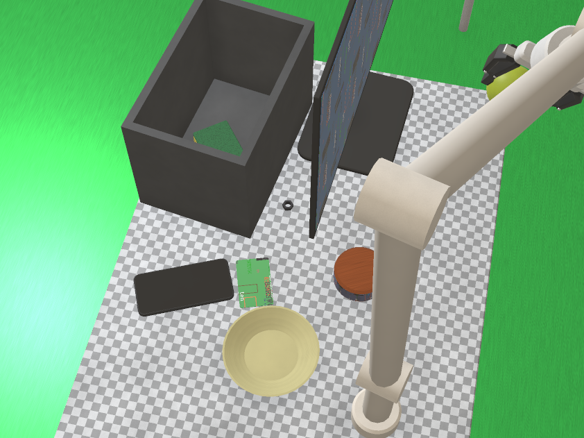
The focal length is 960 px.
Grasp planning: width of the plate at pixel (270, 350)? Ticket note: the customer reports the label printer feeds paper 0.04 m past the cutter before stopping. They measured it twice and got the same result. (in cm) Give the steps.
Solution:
Depth ≈ 147.7 cm
Opposite edges: (237, 384), (304, 317)
Size in pixels = √((304 - 237)² + (384 - 317)²) = 95 px
Actual size = depth × size in pixels / focal length = 147.7 × 95 / 960 = 14.6 cm
